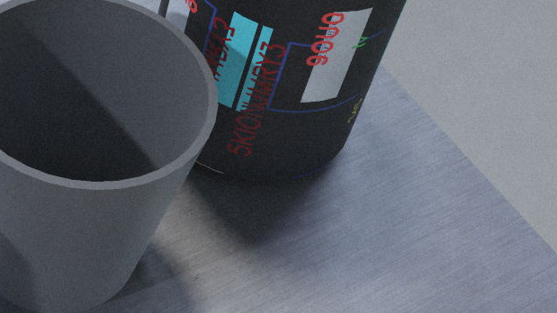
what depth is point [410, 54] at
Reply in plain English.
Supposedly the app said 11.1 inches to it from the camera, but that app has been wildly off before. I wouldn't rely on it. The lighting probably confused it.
I'd say 67.6 inches.
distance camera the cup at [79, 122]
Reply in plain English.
Close to 18.3 inches.
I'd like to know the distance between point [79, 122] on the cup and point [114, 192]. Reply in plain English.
They're about 3.5 inches apart.
